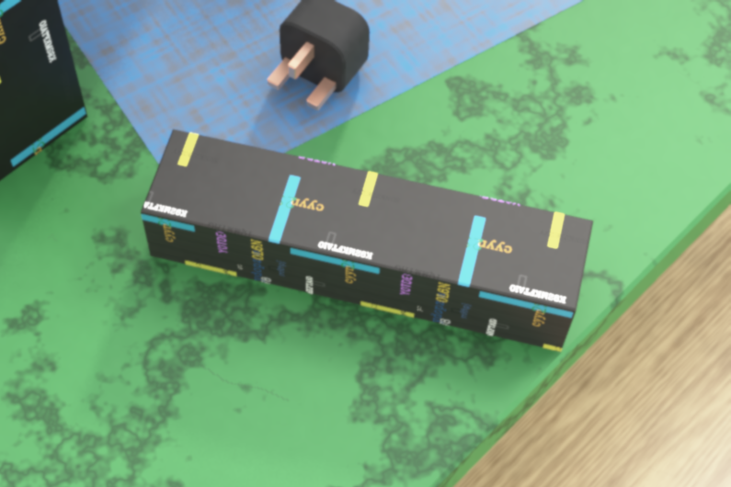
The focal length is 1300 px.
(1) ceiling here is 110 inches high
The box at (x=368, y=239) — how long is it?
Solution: 7.2 inches
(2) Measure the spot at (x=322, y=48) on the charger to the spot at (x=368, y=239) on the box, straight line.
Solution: 4.3 inches
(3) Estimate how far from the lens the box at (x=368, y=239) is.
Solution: 20.9 inches
